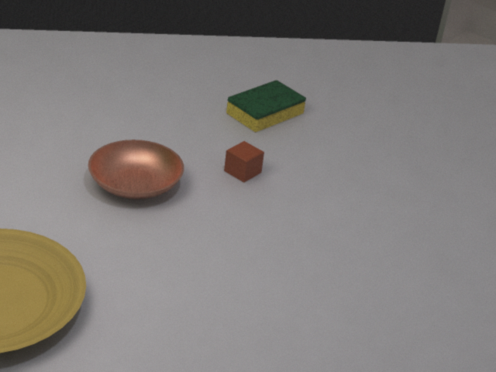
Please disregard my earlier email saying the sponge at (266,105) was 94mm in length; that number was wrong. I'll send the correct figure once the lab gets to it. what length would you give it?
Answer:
100mm
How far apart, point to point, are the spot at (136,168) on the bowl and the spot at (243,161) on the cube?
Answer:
131mm
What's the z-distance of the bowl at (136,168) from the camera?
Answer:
1108mm
